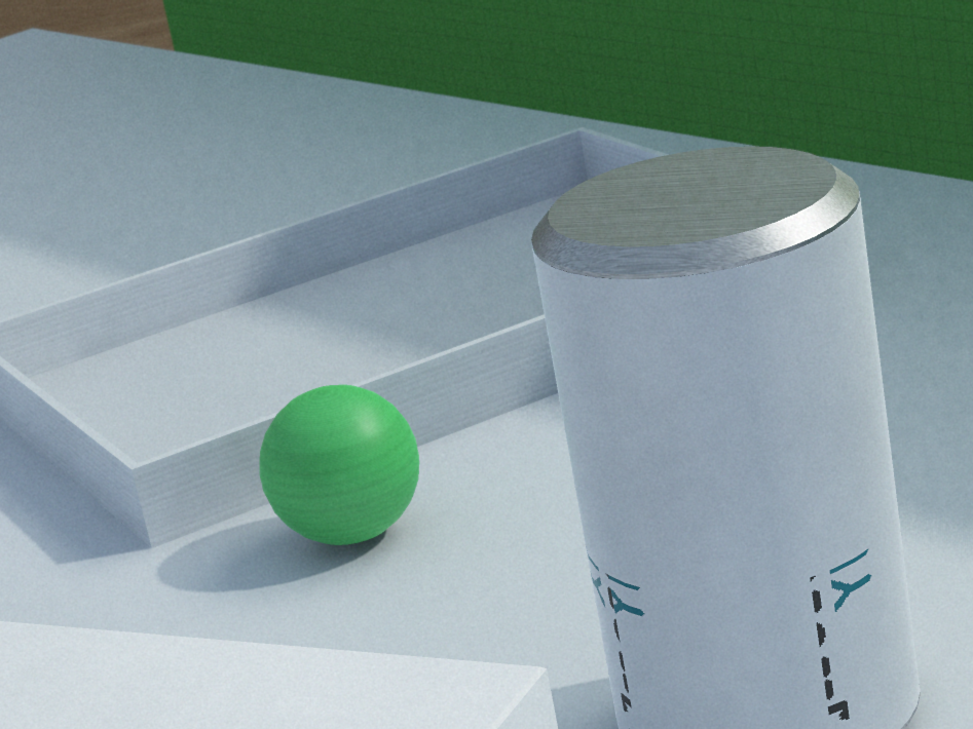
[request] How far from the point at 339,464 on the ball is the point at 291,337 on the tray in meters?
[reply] Around 0.18 meters.
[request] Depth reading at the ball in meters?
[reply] Around 0.619 meters.
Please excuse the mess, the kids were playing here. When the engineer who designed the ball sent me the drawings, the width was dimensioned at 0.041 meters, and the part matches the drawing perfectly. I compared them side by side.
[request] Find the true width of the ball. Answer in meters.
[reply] 0.041 meters.
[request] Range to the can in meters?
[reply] Around 0.459 meters.
